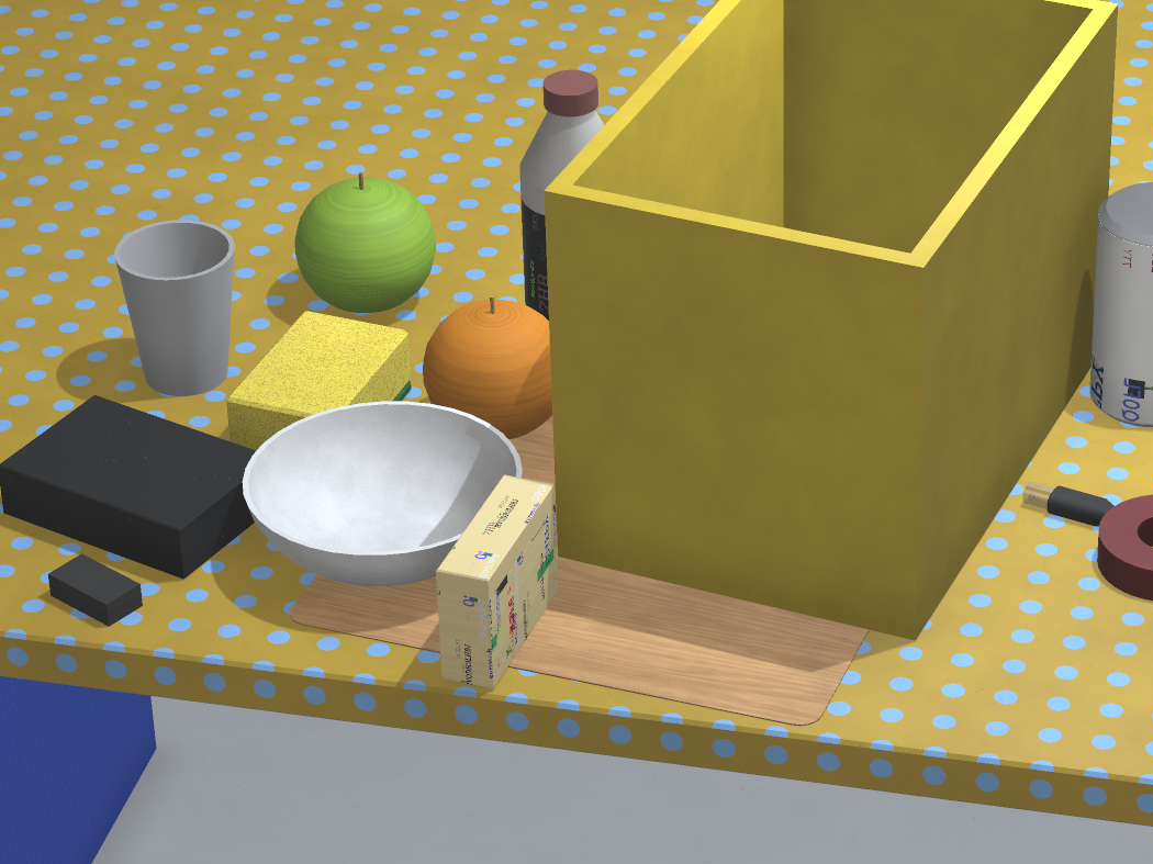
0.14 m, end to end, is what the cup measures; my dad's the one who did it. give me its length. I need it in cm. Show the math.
Actual span ≈ 14.0 cm (from the question)
No estimate is needed, so the answer is 14.0 cm.
